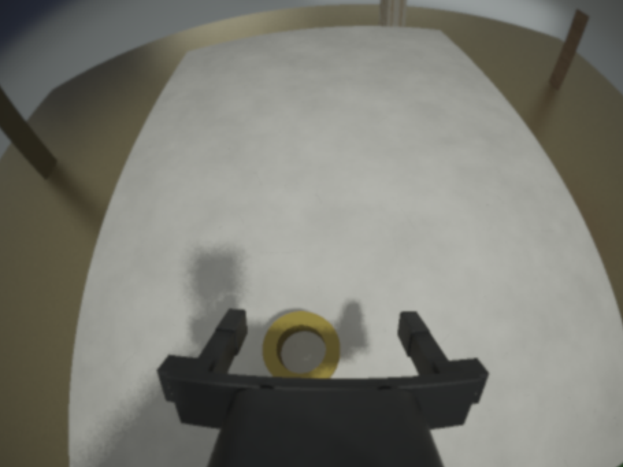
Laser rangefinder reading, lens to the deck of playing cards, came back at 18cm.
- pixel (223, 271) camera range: 24cm
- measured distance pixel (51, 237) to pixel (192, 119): 206cm
